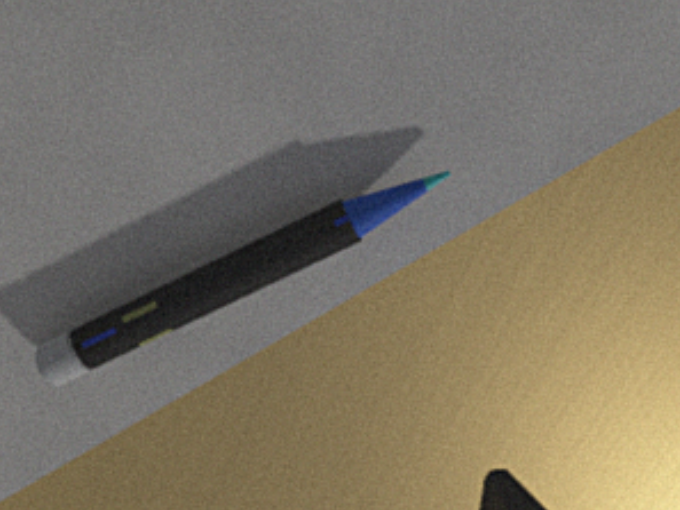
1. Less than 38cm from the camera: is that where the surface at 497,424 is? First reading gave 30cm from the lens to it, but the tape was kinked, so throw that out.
Yes
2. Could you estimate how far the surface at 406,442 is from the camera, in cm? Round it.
25cm
